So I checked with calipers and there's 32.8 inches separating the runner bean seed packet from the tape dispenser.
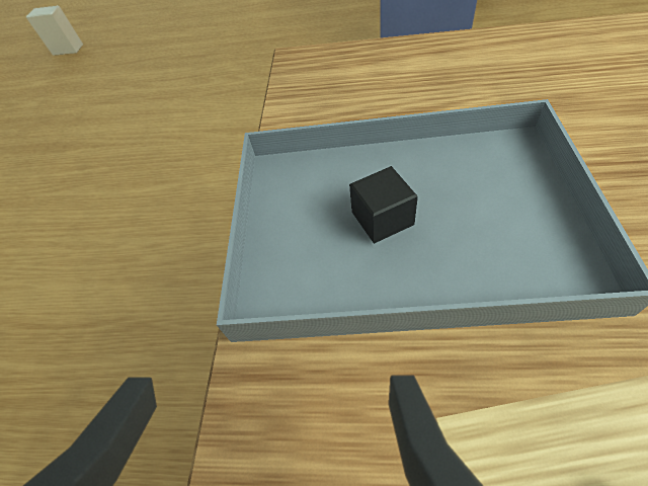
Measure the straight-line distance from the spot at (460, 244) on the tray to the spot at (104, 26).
108.5 inches

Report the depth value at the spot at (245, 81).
69 inches

